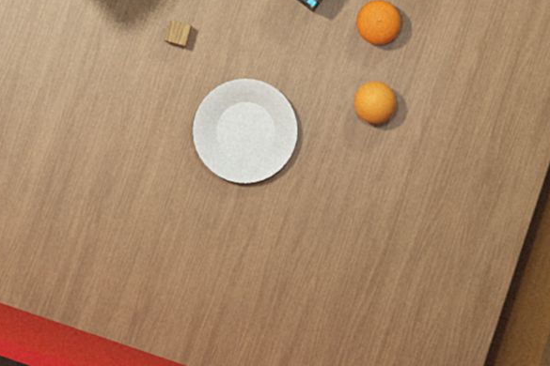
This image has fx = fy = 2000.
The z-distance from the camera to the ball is 10.2 feet.
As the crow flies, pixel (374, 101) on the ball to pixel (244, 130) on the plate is 0.7 feet.
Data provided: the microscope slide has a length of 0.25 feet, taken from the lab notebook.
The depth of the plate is 10.4 feet.
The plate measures 0.5 feet across.
